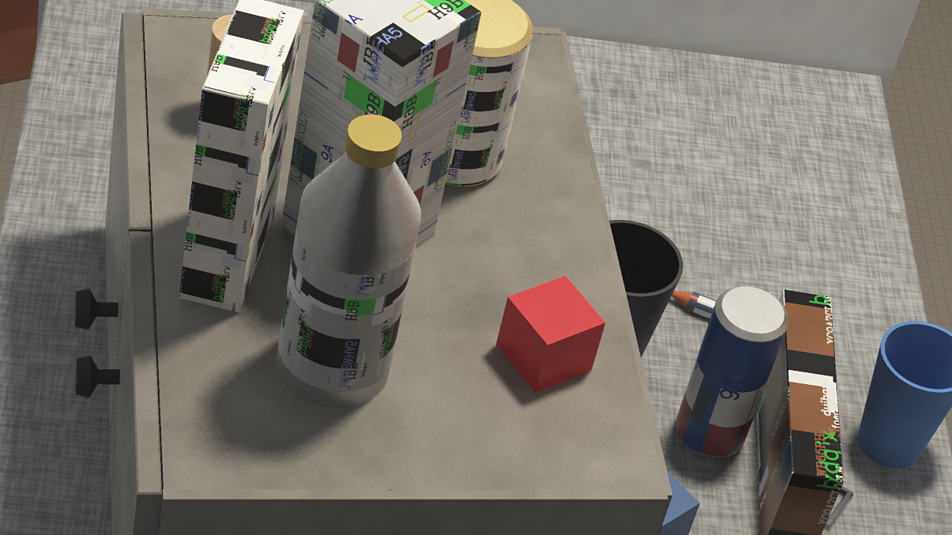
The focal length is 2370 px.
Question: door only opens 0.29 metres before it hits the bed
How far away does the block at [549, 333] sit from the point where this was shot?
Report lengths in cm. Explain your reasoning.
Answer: Physical size ≈ 6.1 cm
Edges: (512, 363), (588, 302)
Apparent size = √((588 - 512)² + (363 - 302)²) = 97 px
Depth = focal length · physical size / apparent size = 2370 · 6.1 / 97 = 149.0 cm
